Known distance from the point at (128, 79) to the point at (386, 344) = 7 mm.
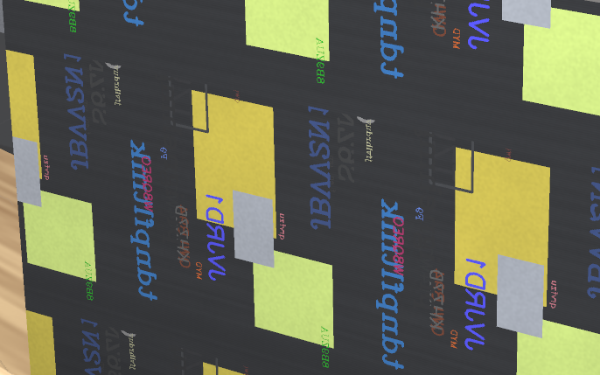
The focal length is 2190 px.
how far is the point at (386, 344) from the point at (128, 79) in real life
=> That 7 mm doesn't fit this picture. I'd estimate 7 cm.
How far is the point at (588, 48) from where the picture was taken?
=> 35.2 cm
